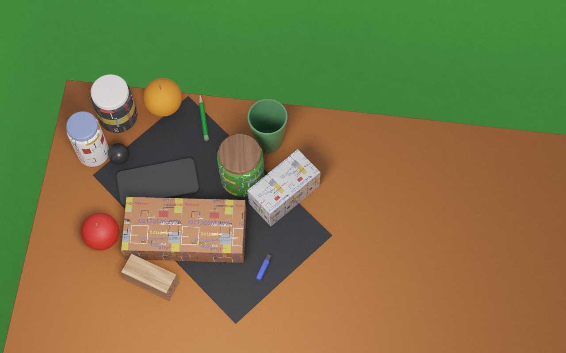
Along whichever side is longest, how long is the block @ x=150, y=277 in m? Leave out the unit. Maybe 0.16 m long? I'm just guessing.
0.1

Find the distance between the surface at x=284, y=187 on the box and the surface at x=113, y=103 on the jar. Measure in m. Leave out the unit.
0.36

